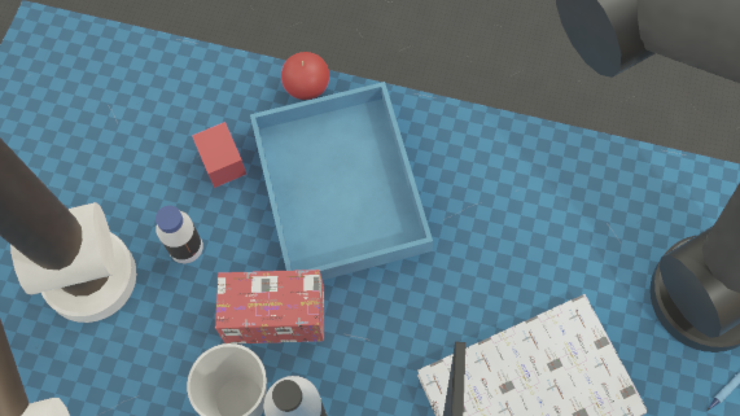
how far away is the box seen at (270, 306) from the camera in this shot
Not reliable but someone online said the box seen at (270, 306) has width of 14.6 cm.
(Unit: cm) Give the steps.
Real size ≈ 12.3 cm
Edges: (216, 308), (323, 305)
Size in the image = sqrt((323 - 216)^2 + (308 - 305)^2) = 107 px
Focal length ≈ 1040 px
Distance from the camera = focal length * real size / size in the image = 1040 * 12.3 / 107 = 119.6 cm
